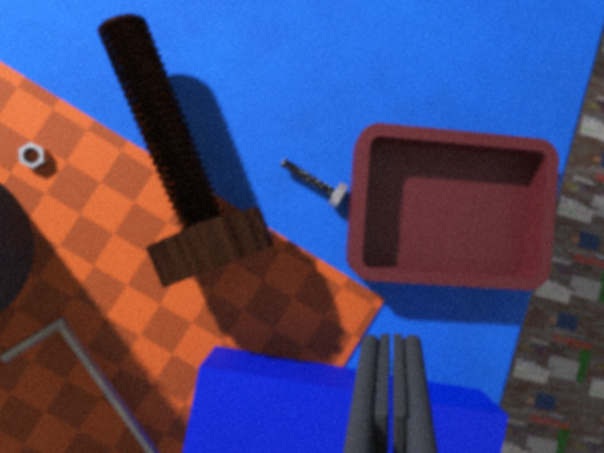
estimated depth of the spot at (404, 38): 252 mm
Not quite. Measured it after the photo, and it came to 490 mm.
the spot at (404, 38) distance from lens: 490 mm
